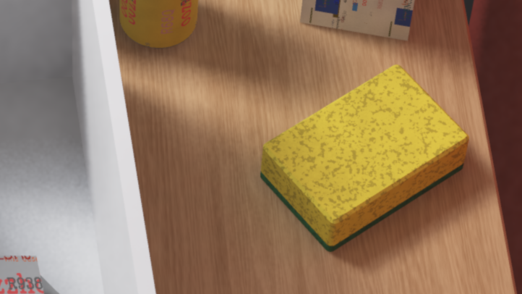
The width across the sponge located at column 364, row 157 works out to 0.08 metres.
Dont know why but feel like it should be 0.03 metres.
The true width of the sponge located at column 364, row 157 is 0.08 metres.
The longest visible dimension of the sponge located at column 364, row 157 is 0.12 metres.
